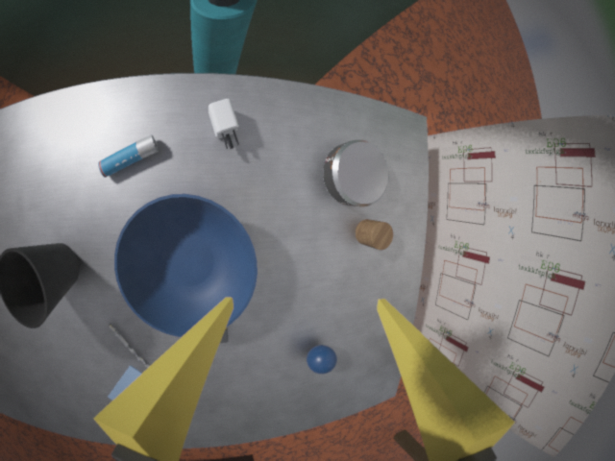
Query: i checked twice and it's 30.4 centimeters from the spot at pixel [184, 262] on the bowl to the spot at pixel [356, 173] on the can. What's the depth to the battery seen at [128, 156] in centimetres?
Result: The depth of the battery seen at [128, 156] is 26.5 centimeters.
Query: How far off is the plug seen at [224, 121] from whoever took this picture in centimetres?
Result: The distance between the lens and the plug seen at [224, 121] is 29.7 centimeters.
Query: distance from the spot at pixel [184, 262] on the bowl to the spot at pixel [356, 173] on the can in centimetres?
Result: A string stretched from the spot at pixel [184, 262] on the bowl to the spot at pixel [356, 173] on the can would measure 30.4 centimeters.
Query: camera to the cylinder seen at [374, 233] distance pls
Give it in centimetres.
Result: The range from the camera to the cylinder seen at [374, 233] is 40.1 centimeters.
